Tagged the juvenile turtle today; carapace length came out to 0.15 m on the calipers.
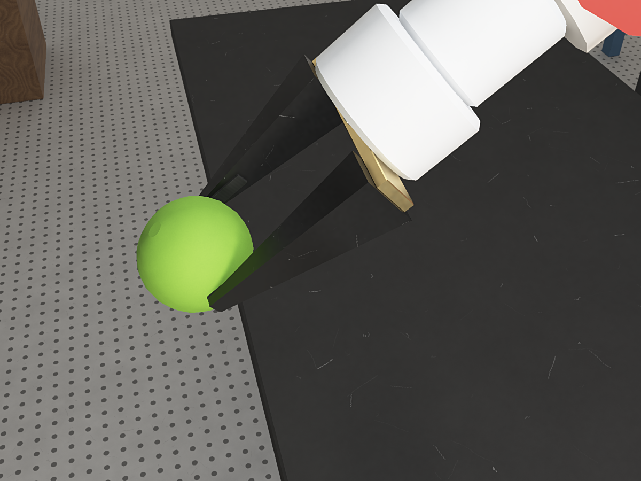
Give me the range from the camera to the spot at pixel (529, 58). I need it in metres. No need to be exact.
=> 0.32
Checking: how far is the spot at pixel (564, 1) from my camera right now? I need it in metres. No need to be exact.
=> 0.29
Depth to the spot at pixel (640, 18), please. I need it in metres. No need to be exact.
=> 0.29
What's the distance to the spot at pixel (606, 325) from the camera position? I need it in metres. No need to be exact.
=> 0.6
